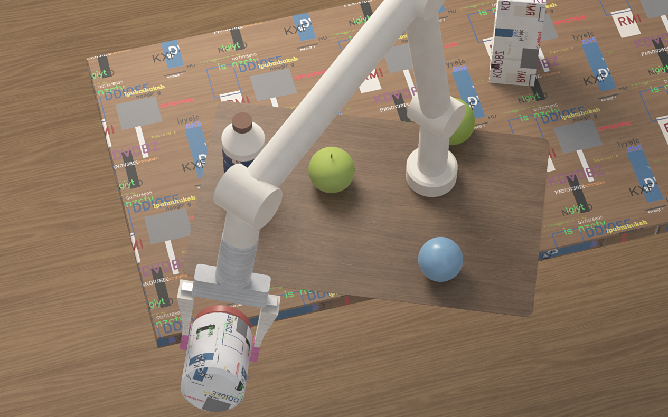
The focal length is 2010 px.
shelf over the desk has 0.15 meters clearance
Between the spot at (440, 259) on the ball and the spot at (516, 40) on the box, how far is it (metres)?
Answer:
0.39 meters
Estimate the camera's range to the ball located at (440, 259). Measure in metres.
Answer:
2.96 meters
